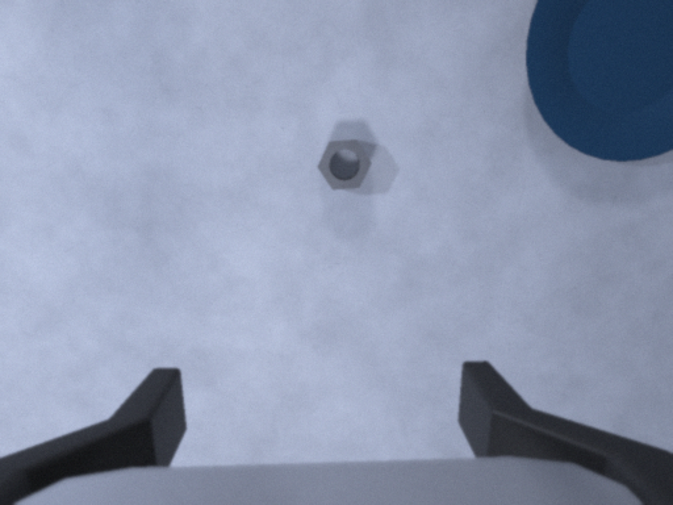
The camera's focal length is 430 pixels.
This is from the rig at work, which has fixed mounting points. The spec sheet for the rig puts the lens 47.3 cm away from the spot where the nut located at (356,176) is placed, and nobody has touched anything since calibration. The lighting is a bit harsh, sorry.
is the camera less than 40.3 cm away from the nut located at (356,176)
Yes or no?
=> No
